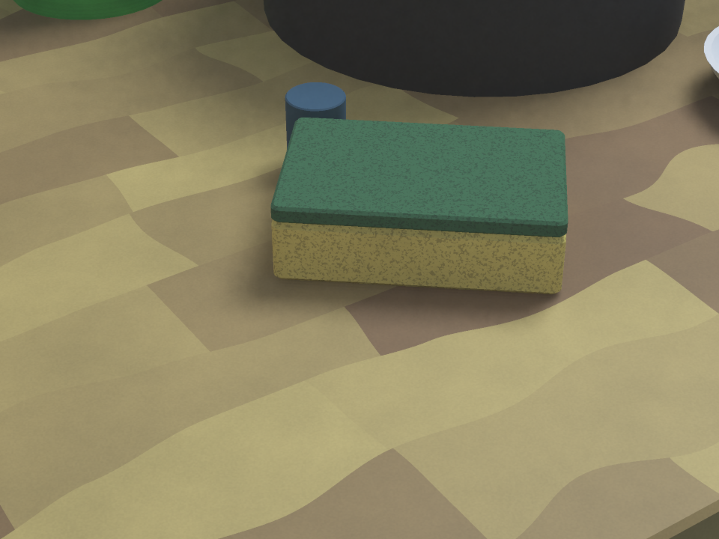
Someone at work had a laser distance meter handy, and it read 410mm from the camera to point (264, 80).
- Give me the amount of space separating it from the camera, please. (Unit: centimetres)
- 41 centimeters
